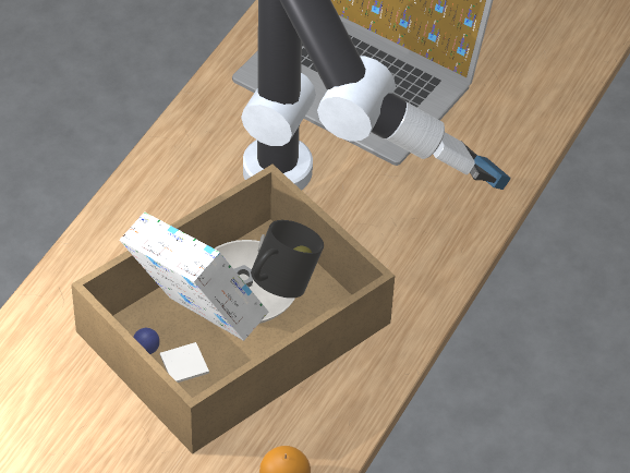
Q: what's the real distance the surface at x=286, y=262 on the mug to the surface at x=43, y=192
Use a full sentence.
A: Between the surface at x=286, y=262 on the mug and the surface at x=43, y=192, the distance is 1.34 m.
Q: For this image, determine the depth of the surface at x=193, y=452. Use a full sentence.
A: The distance from the camera to the surface at x=193, y=452 is 3.04 m.
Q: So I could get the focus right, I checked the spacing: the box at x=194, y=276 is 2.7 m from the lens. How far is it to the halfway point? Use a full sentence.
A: It works out to 1.35 m.
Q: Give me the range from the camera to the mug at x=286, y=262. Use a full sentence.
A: The range from the camera to the mug at x=286, y=262 is 2.83 m.
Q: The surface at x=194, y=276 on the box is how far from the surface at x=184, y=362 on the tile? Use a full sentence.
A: The vector from the surface at x=184, y=362 on the tile to the surface at x=194, y=276 on the box has a length of 0.21 m.
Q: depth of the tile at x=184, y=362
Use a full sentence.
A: The depth at the tile at x=184, y=362 is 2.86 m.
